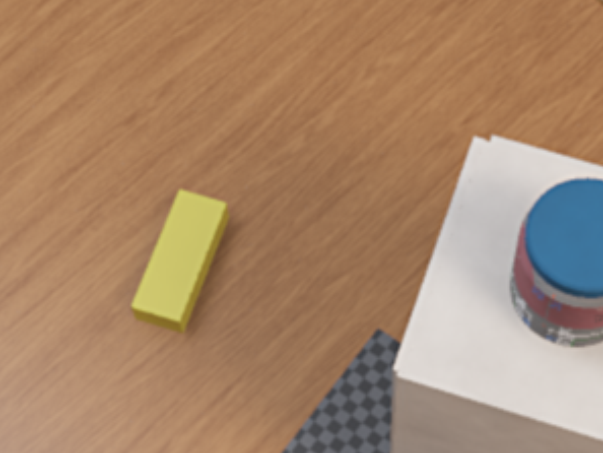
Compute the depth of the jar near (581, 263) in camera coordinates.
It's roughly 1.044 m from the lens.
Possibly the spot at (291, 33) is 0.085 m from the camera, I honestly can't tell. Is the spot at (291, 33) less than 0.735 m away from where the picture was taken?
No.
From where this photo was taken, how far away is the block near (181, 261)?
It's roughly 1.508 m from the lens.
